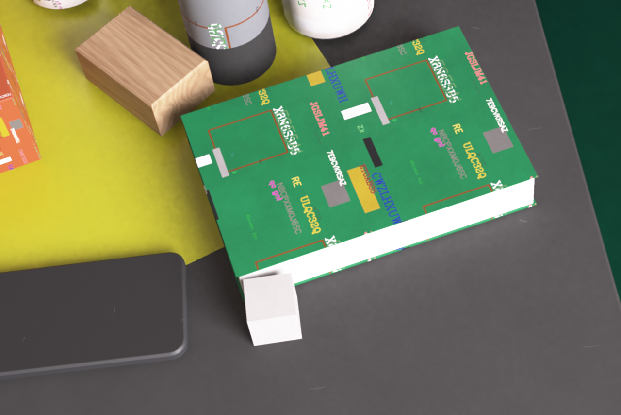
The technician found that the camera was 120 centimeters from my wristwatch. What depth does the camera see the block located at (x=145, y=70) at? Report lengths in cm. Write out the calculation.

True span ≈ 8.9 cm
Endpoints: (97, 31), (195, 107)
Span in pixels = √((195 - 97)² + (107 - 31)²) = 124 px
Focal length ≈ 1360 px
Depth = focal length · true span / span in pixels = 1360 · 8.9 / 124 = 97.6 cm
